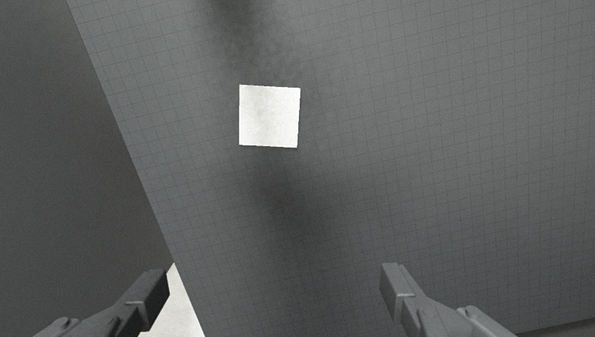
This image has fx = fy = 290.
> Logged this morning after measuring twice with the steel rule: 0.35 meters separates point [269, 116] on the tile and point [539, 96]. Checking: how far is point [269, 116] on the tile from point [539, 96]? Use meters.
0.35 meters.
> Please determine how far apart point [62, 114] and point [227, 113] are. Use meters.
0.554 meters.
